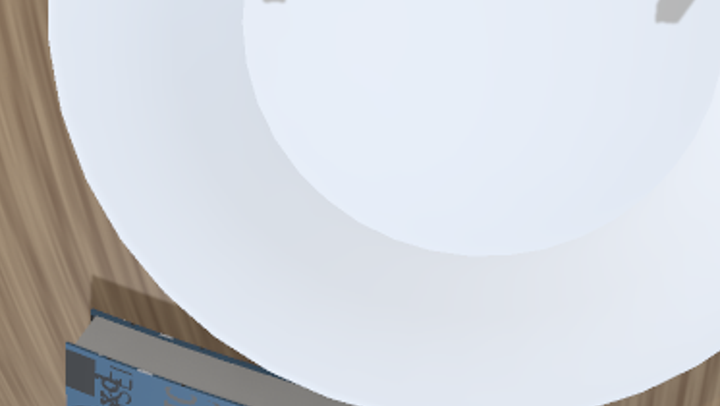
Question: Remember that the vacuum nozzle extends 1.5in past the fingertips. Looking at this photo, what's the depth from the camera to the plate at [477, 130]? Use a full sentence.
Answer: The distance from the camera to the plate at [477, 130] is 5.8in.

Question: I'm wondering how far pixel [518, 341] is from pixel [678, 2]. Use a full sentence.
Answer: A straight line from pixel [678, 2] to pixel [518, 341] would be 3.7in long.

